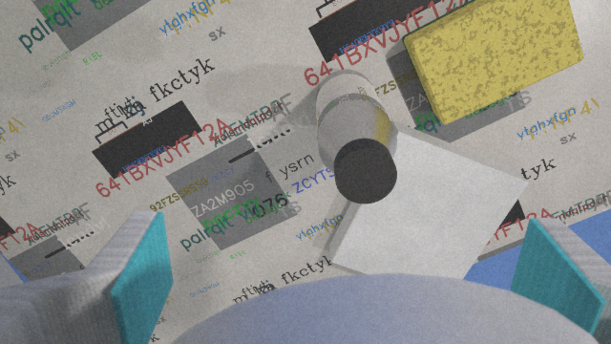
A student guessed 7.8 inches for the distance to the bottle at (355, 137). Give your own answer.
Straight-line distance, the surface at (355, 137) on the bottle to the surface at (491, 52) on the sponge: 5.2 inches.
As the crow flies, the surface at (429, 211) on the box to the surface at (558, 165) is 4.5 inches.
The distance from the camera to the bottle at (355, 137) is 8.8 inches.
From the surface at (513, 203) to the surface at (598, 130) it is 3.5 inches.
